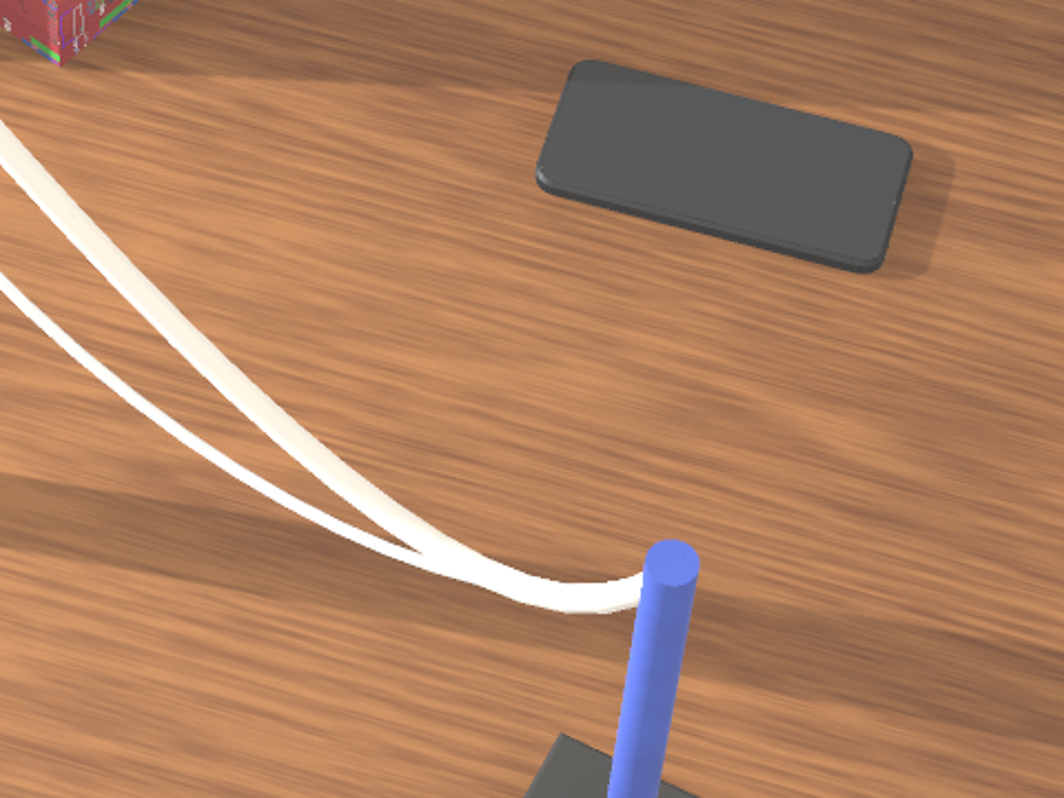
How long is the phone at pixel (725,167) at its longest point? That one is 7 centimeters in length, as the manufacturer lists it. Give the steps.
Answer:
Physical size ≈ 7.0 cm (your figure)
No estimate is needed, so the answer is 7.0 cm.
